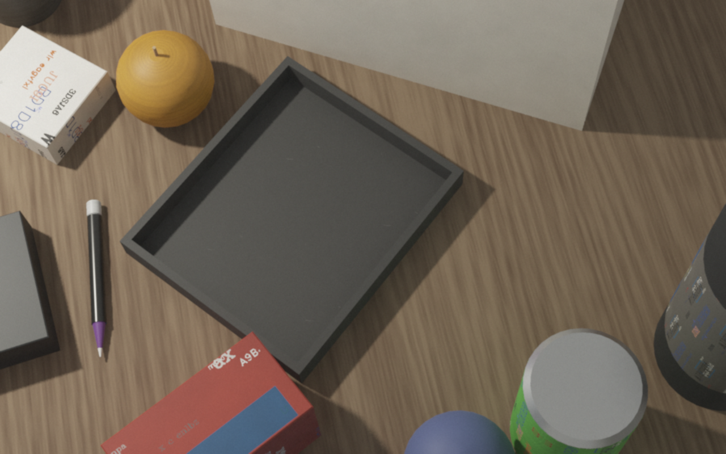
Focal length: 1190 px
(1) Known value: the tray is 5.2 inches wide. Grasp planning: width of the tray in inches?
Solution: 5.2 inches
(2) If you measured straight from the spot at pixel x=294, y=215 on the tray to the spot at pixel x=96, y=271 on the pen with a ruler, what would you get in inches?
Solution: 4.6 inches
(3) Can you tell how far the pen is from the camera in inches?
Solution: 26.6 inches
